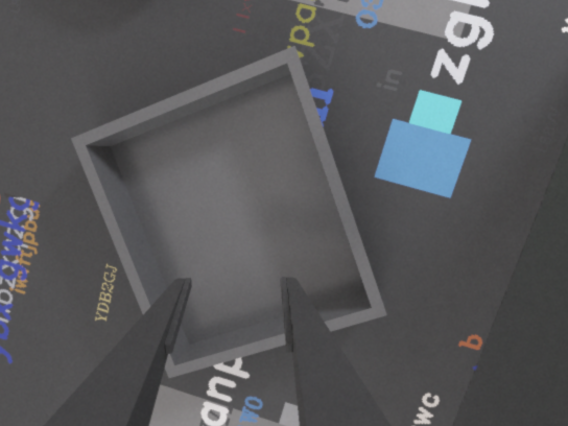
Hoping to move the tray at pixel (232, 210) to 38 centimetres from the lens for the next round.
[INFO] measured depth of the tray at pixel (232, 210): 27.4 centimetres
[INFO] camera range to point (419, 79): 25.6 centimetres
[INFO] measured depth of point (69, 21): 26.8 centimetres
